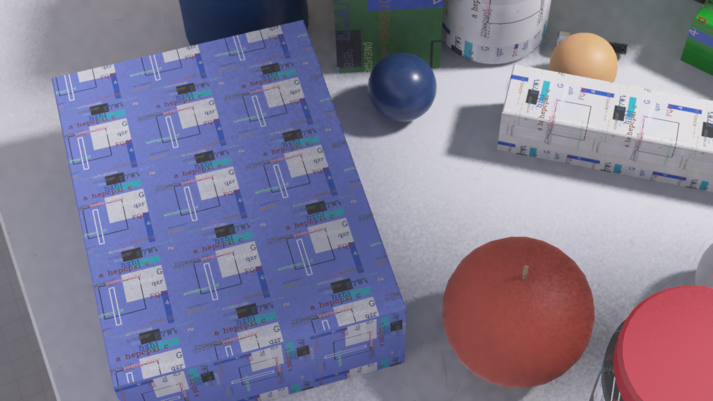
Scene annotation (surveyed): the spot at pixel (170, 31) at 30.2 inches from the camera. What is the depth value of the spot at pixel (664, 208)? About 27.1 inches.
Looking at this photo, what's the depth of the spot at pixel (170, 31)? 30.2 inches.
